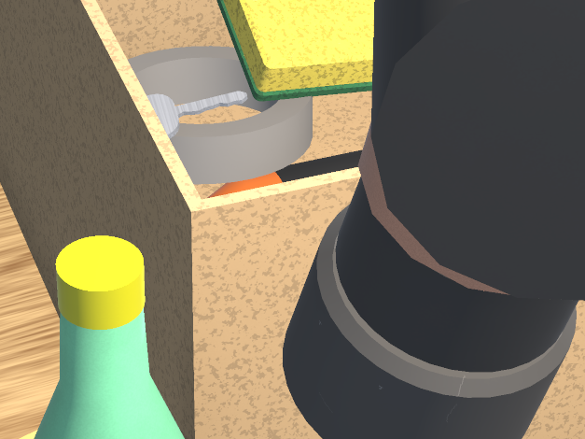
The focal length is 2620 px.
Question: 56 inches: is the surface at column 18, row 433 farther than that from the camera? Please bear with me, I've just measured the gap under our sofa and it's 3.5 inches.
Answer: nope

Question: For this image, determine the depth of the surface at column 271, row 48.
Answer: It's 47.7 inches away.

